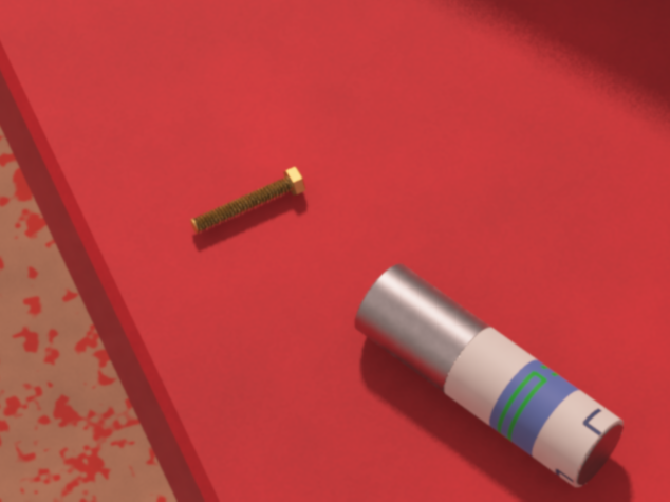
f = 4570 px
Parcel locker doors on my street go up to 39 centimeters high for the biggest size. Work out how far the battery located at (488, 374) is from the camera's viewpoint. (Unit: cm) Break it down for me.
Physical span ≈ 1.4 cm
Endpoints: (465, 407), (511, 341)
Span in the image = √((511 − 465)² + (407 − 341)²) = 80 px
Depth = focal length × physical span / span in the image = 4570 × 1.4 / 80 = 80.0 cm
